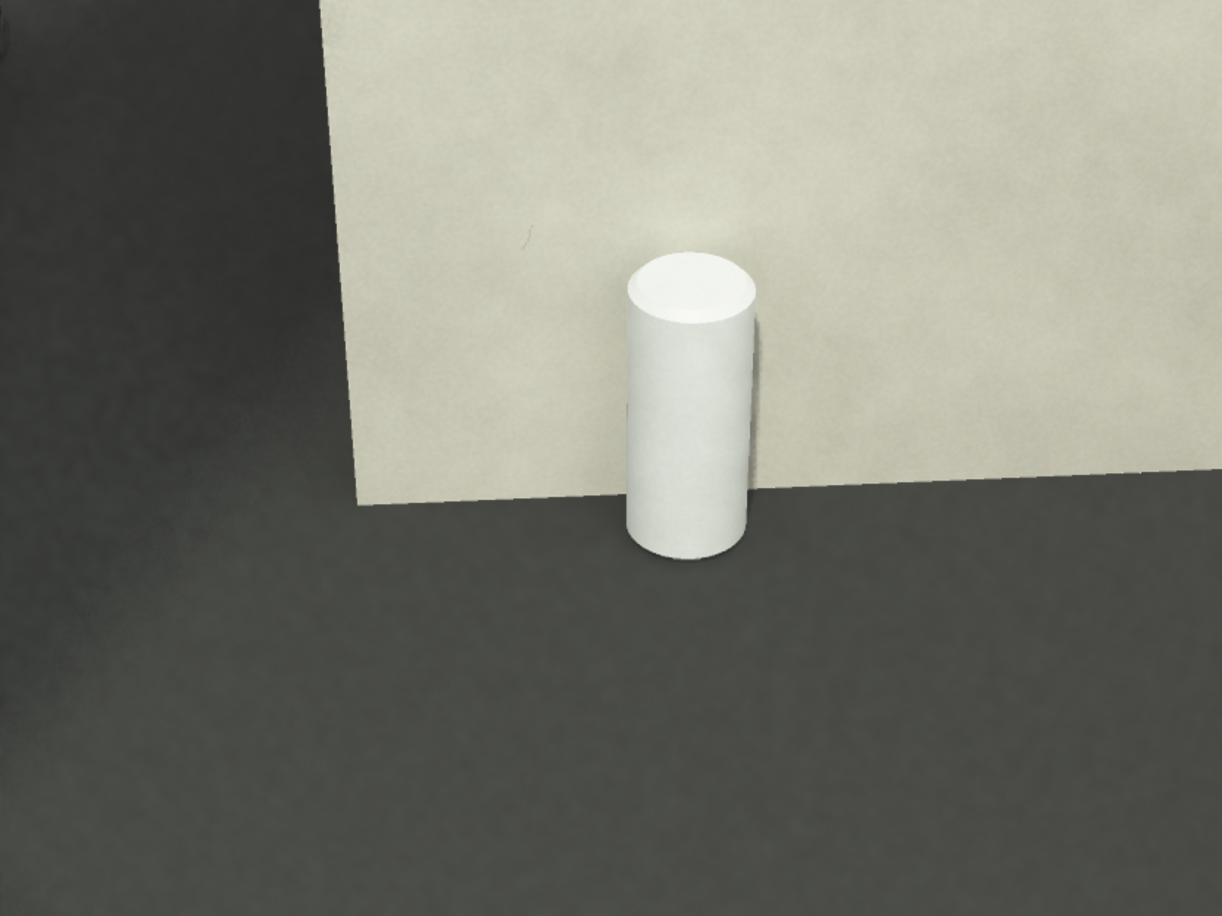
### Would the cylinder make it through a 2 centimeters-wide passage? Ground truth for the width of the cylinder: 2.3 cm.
no

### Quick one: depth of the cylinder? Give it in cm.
44.4 centimeters

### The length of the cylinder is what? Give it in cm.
6 centimeters

